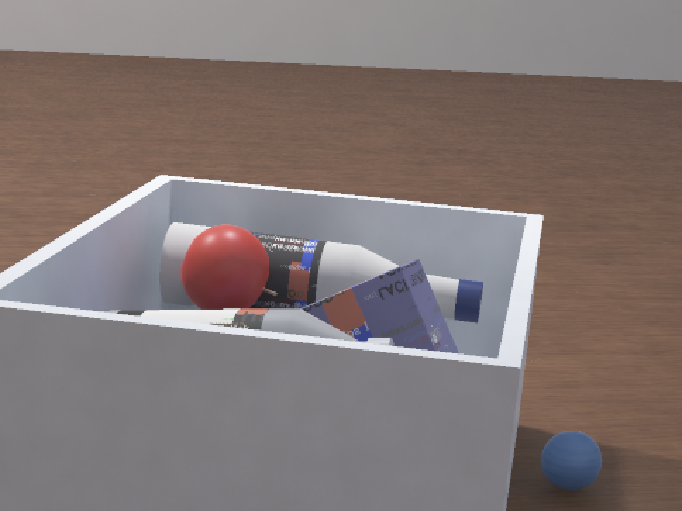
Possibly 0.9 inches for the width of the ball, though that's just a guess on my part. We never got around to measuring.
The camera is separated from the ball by 40.3 inches.
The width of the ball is 1.6 inches.
